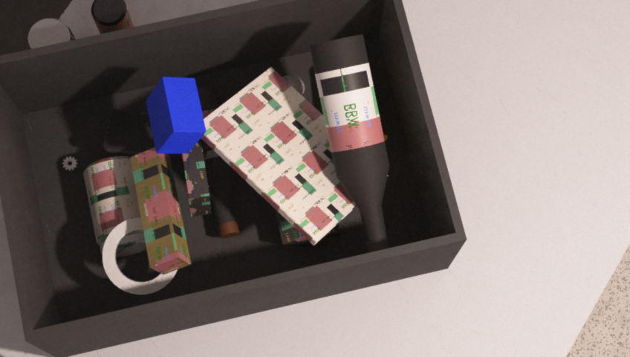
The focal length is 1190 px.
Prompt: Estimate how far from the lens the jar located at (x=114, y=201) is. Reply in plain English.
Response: The z-distance from the camera to the jar located at (x=114, y=201) is 1.74 m.

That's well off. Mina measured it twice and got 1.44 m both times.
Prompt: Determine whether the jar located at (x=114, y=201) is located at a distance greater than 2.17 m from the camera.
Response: no

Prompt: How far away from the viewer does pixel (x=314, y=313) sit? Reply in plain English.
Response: The z-distance from the camera to pixel (x=314, y=313) is 1.48 m.

